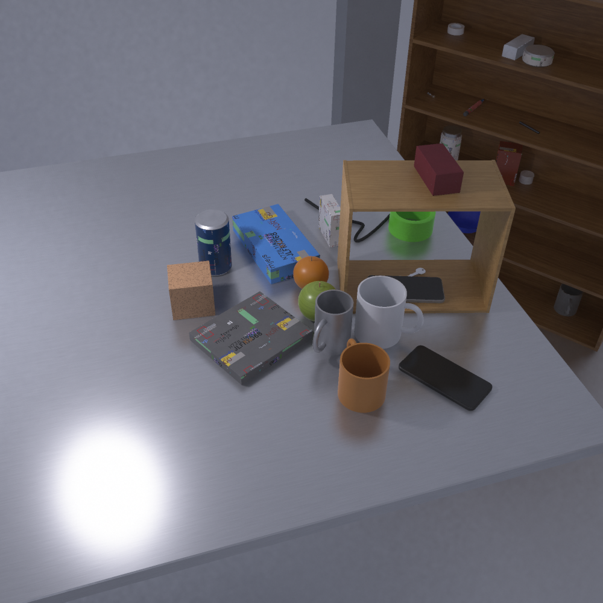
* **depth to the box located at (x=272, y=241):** 147.9 cm
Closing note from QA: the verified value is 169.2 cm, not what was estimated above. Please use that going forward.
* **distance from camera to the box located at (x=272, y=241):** 169.2 cm
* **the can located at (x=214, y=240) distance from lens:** 159.3 cm
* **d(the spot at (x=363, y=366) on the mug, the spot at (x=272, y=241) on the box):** 42.9 cm
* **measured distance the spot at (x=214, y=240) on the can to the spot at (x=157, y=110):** 288.7 cm
